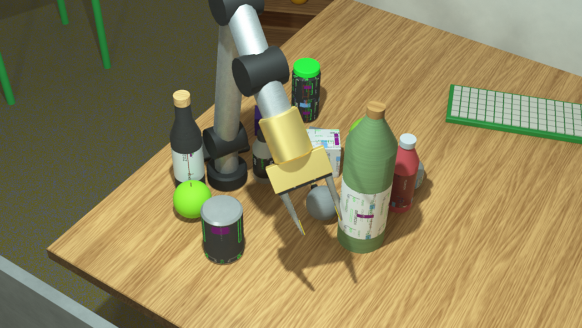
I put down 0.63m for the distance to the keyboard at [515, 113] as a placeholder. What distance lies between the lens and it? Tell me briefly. Somewhere near 1.64m.
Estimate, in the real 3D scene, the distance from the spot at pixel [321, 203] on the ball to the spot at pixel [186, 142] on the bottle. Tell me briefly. Around 0.27m, point to point.
